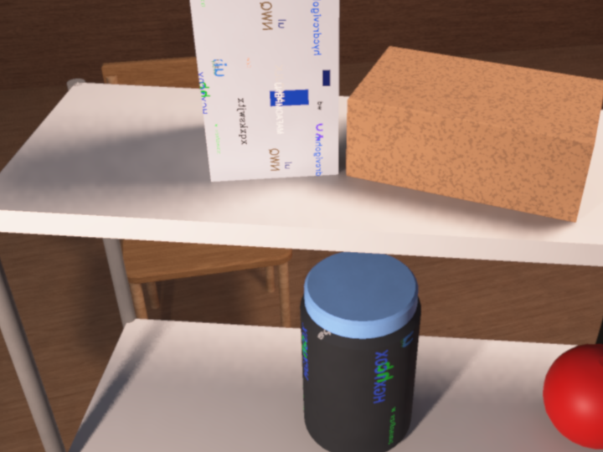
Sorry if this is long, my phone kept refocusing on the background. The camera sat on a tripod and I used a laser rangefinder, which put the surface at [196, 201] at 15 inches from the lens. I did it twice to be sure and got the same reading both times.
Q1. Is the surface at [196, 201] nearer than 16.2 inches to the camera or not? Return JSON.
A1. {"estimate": true}

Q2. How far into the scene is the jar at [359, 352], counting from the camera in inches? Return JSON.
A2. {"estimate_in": 17}

